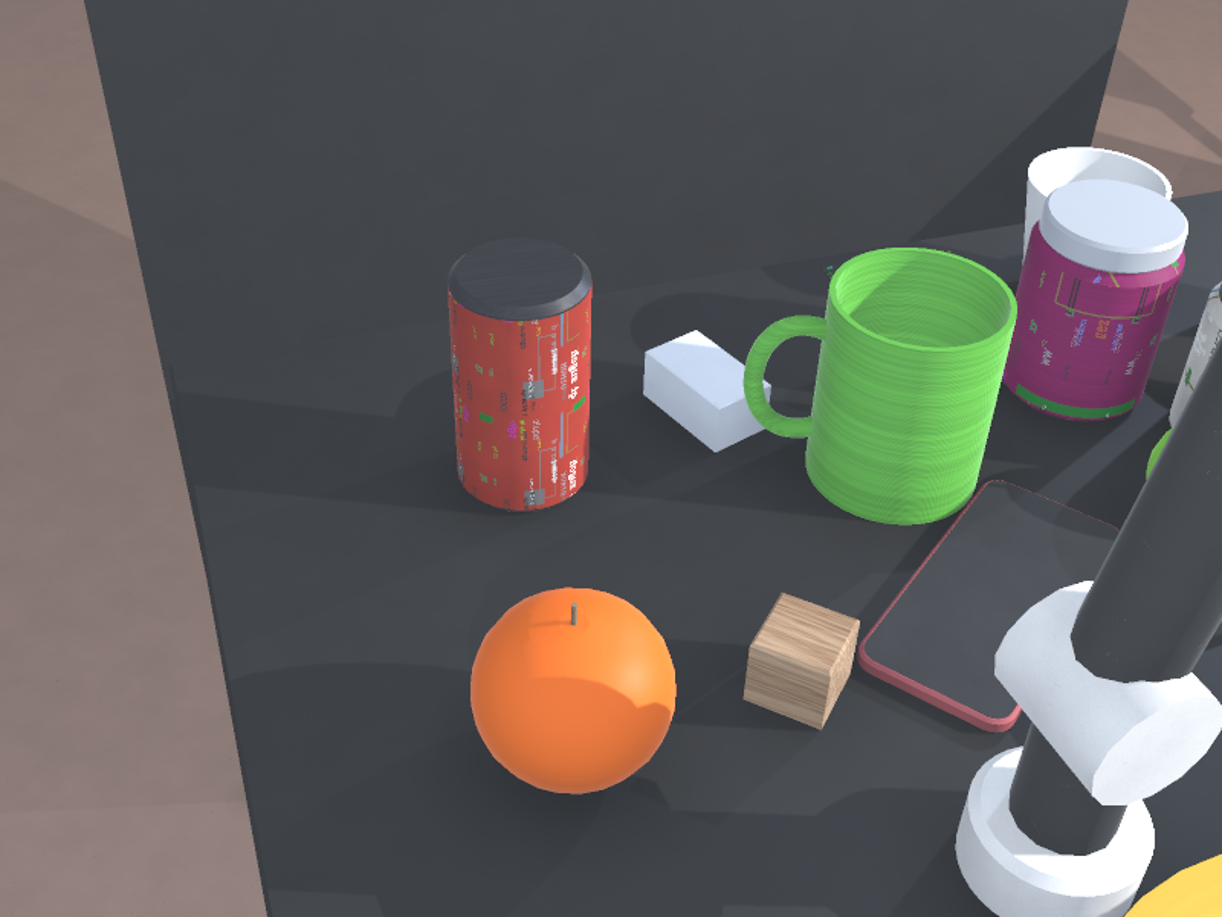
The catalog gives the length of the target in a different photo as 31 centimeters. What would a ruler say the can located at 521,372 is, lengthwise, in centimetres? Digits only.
13.2

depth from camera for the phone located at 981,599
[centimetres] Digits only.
67.9

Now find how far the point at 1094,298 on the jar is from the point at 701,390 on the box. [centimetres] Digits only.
20.2

